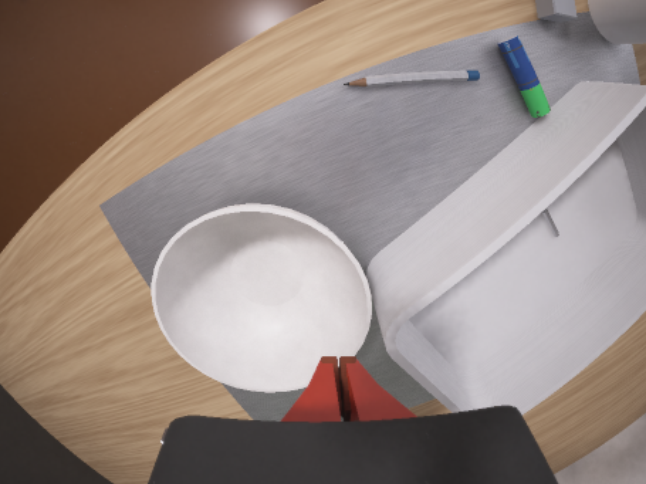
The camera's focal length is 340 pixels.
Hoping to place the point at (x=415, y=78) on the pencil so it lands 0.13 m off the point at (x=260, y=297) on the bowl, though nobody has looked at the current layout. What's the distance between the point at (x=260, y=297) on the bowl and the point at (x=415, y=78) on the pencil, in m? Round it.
About 0.21 m.
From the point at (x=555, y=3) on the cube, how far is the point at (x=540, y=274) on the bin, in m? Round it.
About 0.25 m.
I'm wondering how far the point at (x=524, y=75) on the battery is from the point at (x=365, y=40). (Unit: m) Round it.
It comes to 0.12 m.
